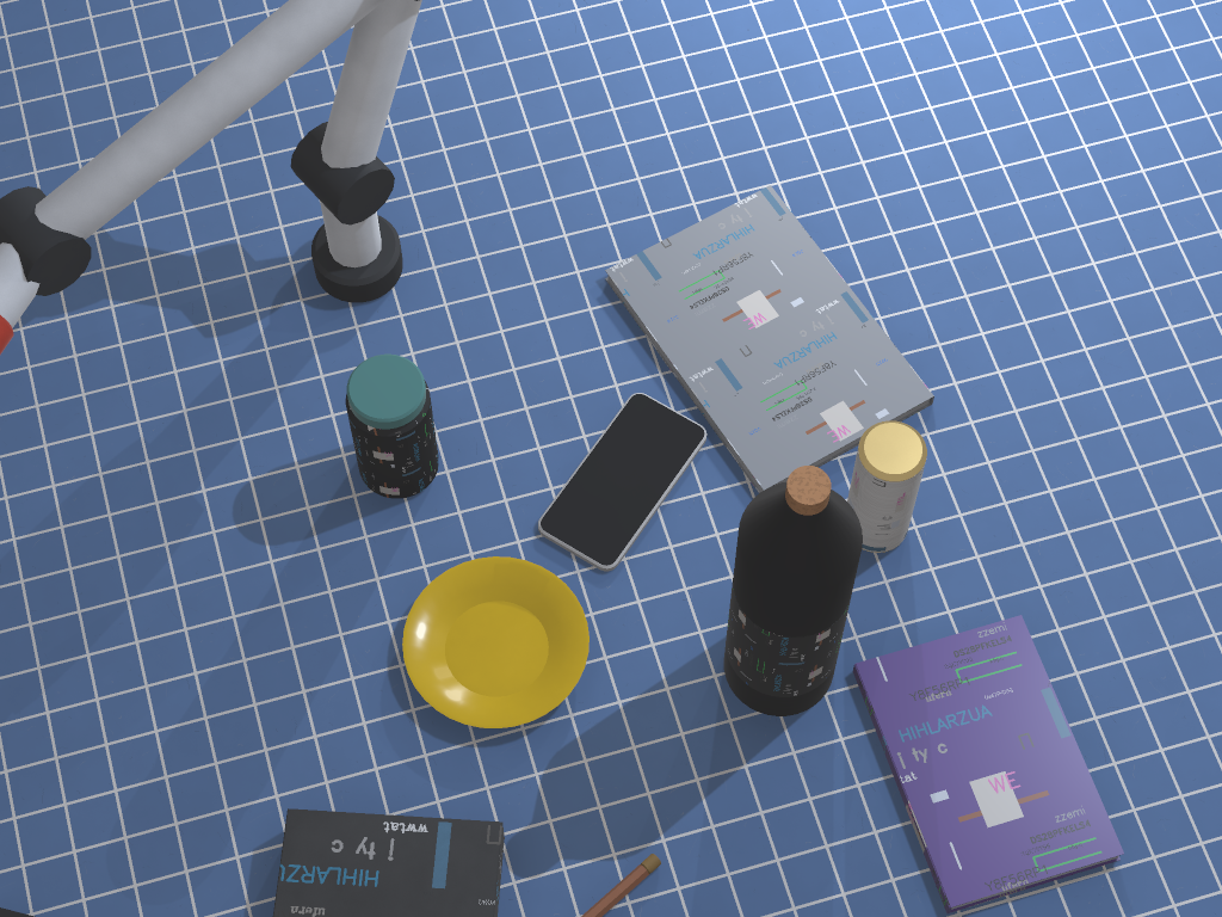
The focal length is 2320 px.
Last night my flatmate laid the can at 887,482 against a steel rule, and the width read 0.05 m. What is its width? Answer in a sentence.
It's 0.05 m.
